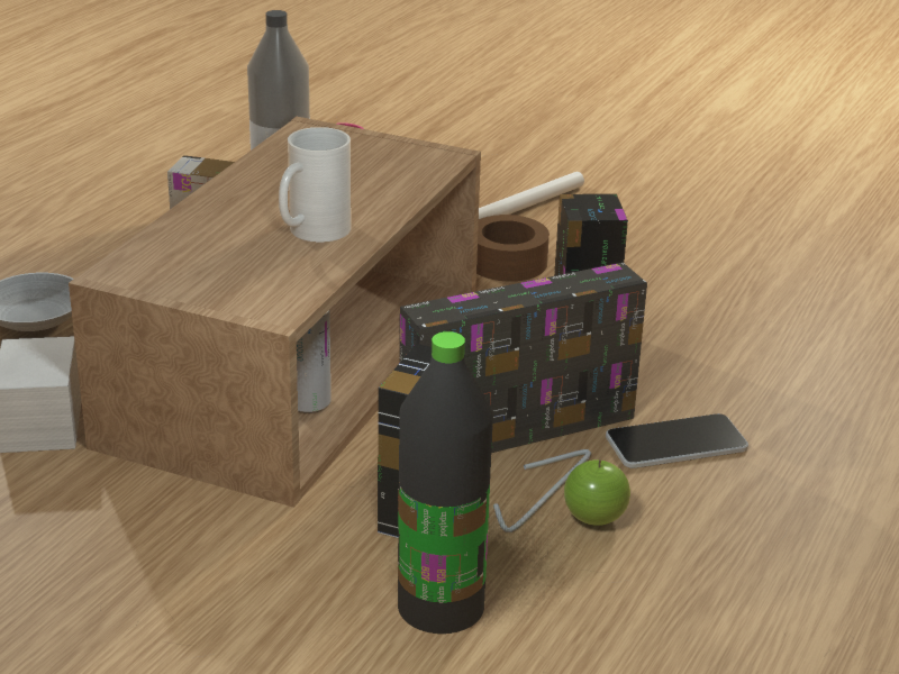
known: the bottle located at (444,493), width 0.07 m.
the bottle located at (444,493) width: 0.07 m
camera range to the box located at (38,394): 1.46 m
